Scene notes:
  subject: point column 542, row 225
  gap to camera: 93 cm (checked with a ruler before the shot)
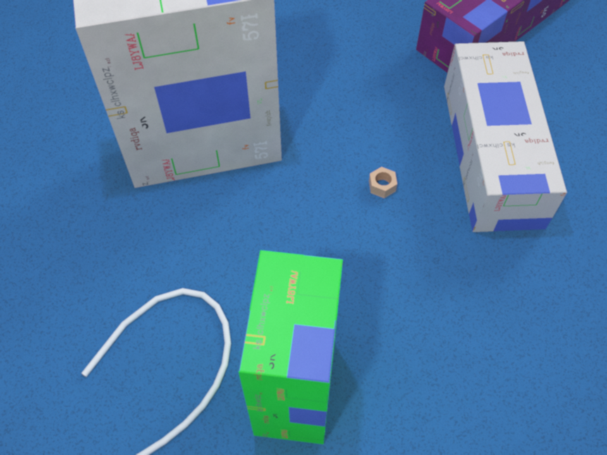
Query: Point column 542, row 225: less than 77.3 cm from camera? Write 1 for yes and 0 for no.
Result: 0
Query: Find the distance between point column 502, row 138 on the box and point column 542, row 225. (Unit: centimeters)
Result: about 13.1 cm
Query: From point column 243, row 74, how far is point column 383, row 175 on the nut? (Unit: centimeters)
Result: about 25.6 cm
